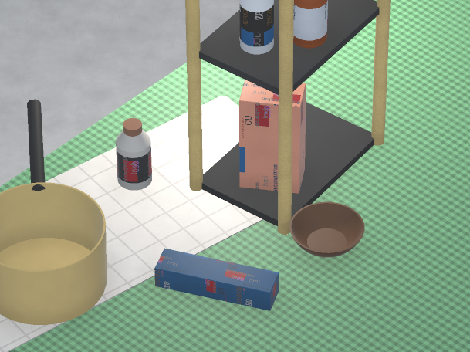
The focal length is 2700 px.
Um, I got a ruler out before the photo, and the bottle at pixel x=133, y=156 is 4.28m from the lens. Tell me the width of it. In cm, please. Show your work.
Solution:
Distance ≈ 428.0 cm (as stated)
Opposite edges: (117, 155), (151, 153)
Size in pixels = √((151 - 117)² + (155 - 153)²) = 34 px
Actual size = distance × size in pixels / focal length = 428.0 × 34 / 2700 = 5.4 cm
